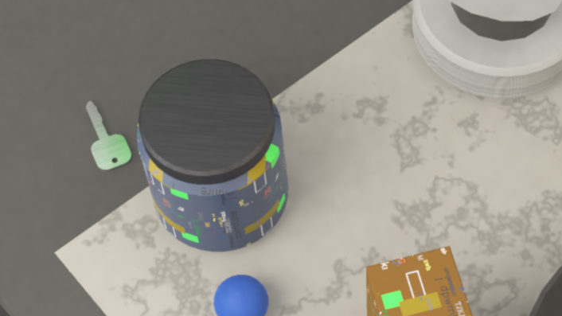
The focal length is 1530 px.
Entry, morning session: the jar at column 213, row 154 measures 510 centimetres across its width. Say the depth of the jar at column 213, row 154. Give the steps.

510 centimetres can't be right, so I'll go by the picture.
Real size ≈ 8.2 cm
Opposite edges: (143, 165), (284, 145)
Size in pixels = √((284 − 143)² + (165 − 145)²) = 142 px
Distance from the camera = focal length × real size ÷ size in pixels = 1530 × 8.2 ÷ 142 = 88.4 cm
